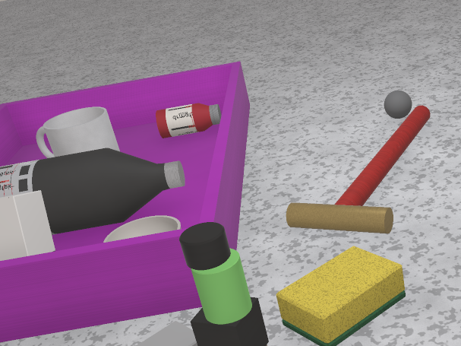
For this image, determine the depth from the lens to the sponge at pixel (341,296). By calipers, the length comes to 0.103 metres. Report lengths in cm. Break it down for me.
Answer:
Physical size = 10.3 cm (from the question)
Edge pixels: (291, 329), (396, 263)
Apparent size = √((396 - 291)² + (329 - 263)²) = 124 px
Focal length ≈ 680 px
Depth = focal length · physical size / apparent size = 680 · 10.3 / 124 = 56.5 cm
